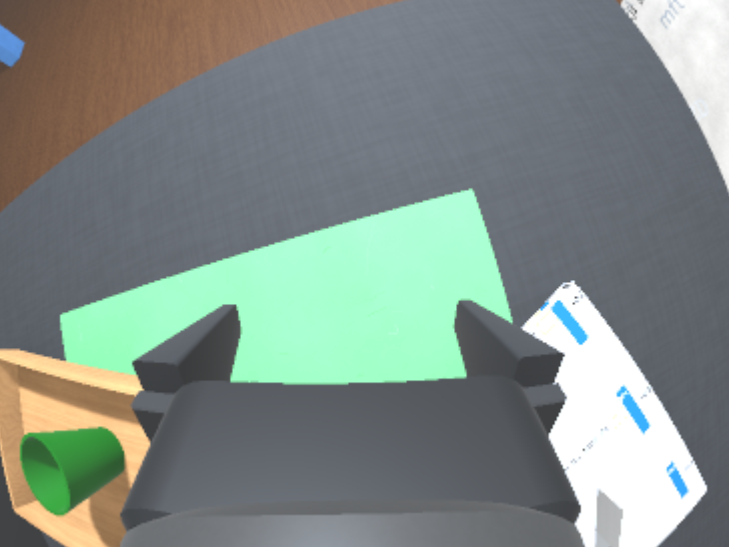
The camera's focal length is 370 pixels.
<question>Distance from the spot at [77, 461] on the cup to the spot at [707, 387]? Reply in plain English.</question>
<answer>That's roughly 49.1 centimetres.</answer>
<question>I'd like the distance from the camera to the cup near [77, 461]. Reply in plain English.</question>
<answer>Maybe 18 centimetres.</answer>
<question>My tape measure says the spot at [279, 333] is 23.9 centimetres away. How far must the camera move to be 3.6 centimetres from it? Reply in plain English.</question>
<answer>That would be 20.3 centimetres.</answer>
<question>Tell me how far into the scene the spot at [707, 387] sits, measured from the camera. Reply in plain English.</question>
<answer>Depth: 19.9 centimetres.</answer>
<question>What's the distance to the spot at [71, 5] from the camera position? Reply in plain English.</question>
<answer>123.5 centimetres from the camera.</answer>
